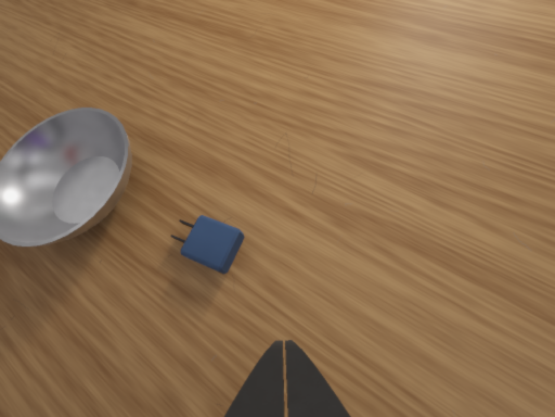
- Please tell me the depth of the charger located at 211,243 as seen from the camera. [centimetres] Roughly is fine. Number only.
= 21
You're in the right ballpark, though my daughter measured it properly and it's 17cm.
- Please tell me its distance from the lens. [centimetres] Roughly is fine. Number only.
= 17
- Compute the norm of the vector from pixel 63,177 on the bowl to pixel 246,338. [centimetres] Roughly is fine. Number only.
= 18
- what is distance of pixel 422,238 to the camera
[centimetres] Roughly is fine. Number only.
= 16
